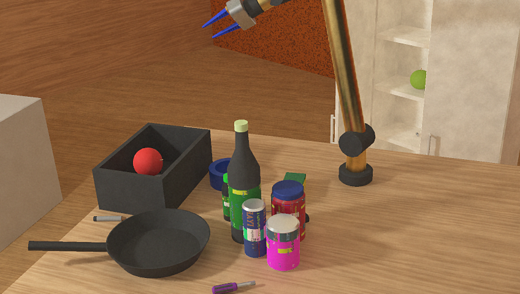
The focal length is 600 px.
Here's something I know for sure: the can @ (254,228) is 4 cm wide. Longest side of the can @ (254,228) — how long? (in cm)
11 cm.
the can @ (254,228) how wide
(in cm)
4 cm
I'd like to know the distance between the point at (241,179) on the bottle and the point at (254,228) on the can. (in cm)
Straight line: 9 cm.
